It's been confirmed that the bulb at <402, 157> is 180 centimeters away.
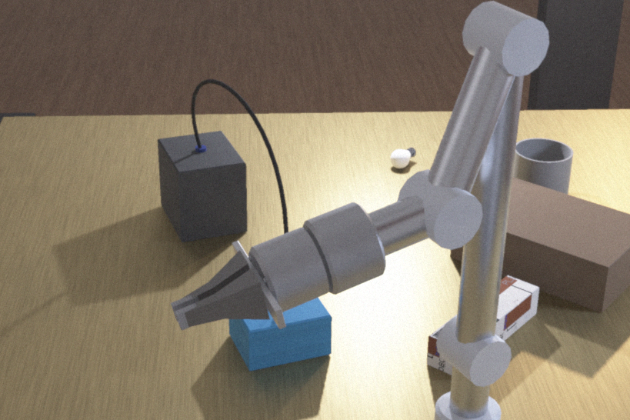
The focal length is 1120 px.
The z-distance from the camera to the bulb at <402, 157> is 180 centimeters.
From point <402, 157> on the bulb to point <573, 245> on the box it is 41.8 centimeters.
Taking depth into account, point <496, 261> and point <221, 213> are 58.2 centimeters apart.
